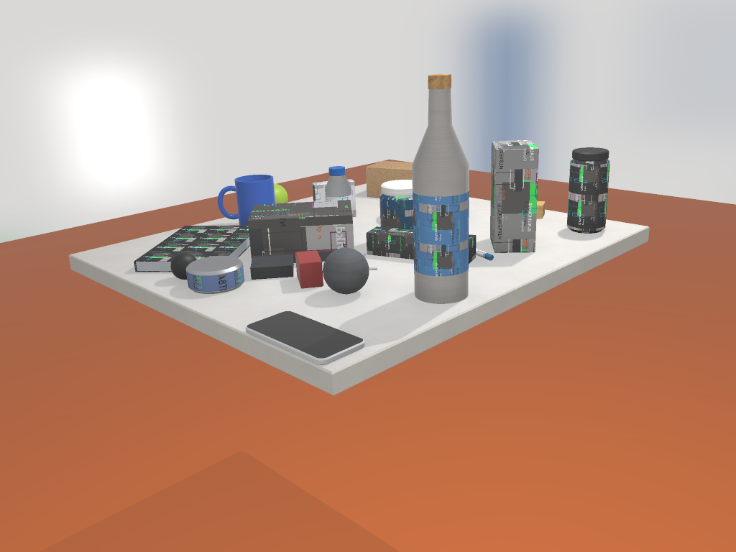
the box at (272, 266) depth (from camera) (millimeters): 1103
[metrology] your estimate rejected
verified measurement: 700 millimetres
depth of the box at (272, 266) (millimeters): 700
